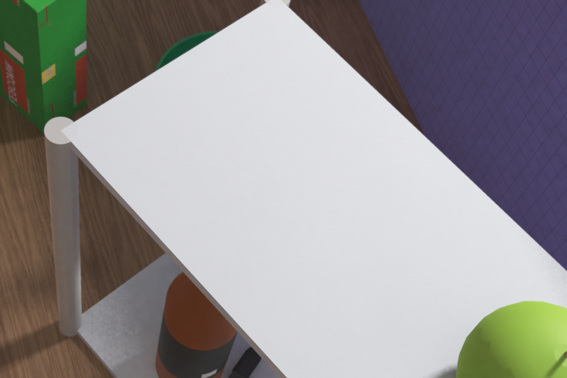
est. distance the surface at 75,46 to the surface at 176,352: 11.8 inches
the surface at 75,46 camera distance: 34.2 inches
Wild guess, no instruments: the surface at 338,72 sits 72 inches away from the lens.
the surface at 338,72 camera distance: 25 inches
